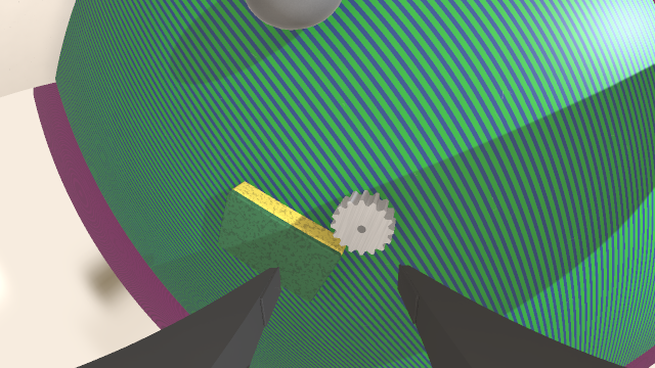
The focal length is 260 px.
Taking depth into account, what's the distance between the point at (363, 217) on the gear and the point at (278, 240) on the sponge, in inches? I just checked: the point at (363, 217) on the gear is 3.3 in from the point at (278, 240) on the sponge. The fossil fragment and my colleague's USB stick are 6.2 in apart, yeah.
3.3 in
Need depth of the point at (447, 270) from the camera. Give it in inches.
8.9 in
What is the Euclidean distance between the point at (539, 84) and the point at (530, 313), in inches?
9.7 in
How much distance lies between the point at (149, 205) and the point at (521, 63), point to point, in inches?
18.9 in
